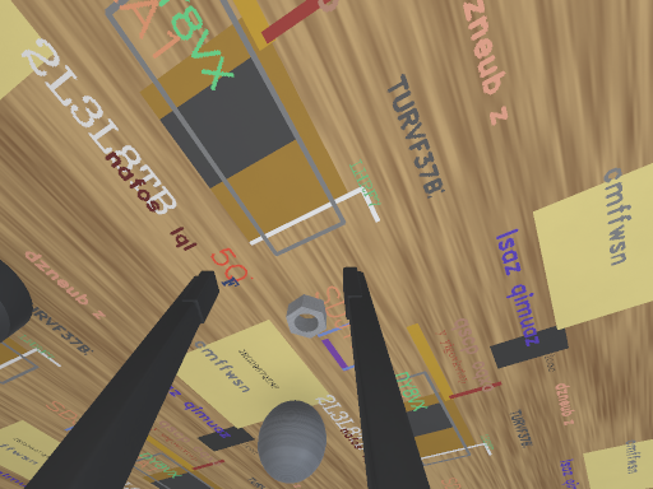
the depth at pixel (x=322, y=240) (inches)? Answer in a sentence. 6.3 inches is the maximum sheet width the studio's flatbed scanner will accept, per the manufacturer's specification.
I'd say 7.1 inches.

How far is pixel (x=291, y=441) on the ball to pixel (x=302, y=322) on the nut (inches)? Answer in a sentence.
It comes to 3.6 inches.

